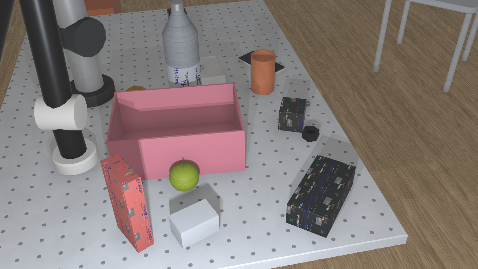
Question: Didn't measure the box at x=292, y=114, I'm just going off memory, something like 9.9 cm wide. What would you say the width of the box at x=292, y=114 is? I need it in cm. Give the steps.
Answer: Distance ≈ 118.7 cm
Edge pixels: (279, 113), (305, 116)
Size in pixels = sqrt((305 - 279)^2 + (116 - 113)^2) = 26 px
Focal length ≈ 470 px
Physical size = distance * size in pixels / focal length = 118.7 * 26 / 470 = 6.6 cm
